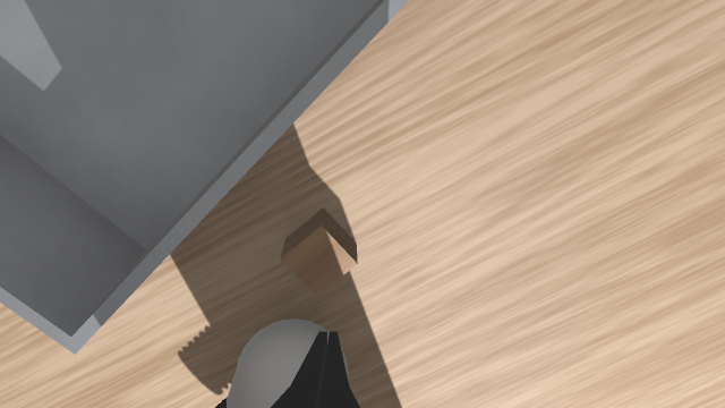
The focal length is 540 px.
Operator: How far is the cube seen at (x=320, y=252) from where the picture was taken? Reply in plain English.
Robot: I'd estimate 10 in.
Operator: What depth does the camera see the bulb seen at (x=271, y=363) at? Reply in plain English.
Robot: Estimated at 9 in.
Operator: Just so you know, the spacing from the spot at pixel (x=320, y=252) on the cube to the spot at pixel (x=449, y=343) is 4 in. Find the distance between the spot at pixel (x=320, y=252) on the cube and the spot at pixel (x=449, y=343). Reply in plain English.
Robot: The stated value is 4 in.
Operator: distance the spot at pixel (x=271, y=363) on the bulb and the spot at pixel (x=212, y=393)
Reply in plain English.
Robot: Straight line: 3 in.
